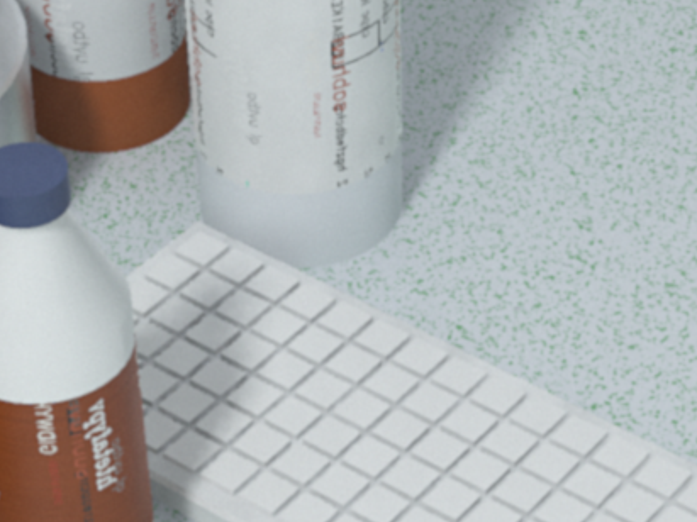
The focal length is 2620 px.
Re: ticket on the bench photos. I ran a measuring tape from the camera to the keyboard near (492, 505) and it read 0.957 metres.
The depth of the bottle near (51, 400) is 0.868 metres.
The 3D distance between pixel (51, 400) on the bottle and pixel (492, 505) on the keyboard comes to 0.181 metres.
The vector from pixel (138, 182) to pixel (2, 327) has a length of 0.289 metres.
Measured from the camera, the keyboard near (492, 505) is 0.957 metres away.
